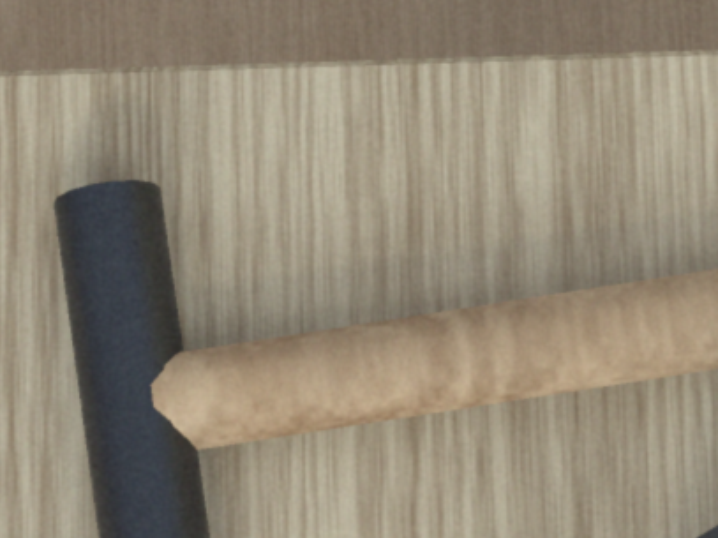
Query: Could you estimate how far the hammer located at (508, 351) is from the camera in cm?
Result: 102.2
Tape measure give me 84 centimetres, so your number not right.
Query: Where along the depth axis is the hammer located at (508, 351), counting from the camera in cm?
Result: 84
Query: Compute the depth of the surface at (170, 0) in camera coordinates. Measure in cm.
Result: 162
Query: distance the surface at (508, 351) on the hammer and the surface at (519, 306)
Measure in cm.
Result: 1.1
